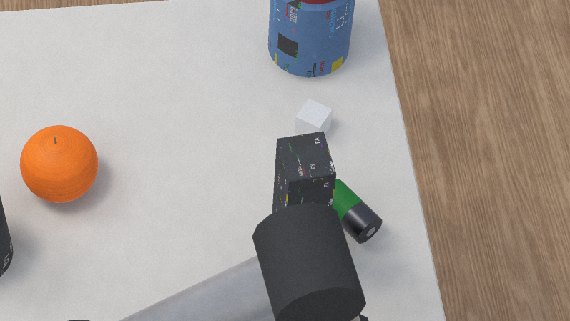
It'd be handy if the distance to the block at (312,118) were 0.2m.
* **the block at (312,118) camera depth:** 1.4m.
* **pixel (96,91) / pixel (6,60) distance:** 0.1m.
